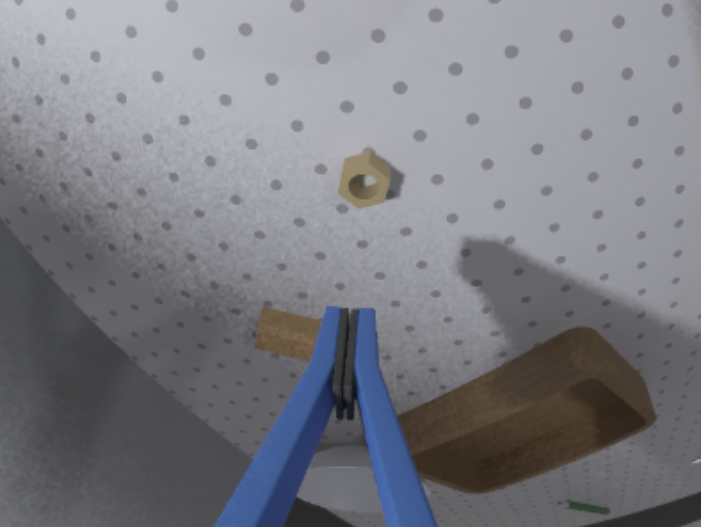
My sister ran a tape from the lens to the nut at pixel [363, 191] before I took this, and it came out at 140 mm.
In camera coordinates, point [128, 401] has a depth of 432 mm.
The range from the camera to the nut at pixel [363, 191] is 140 mm.
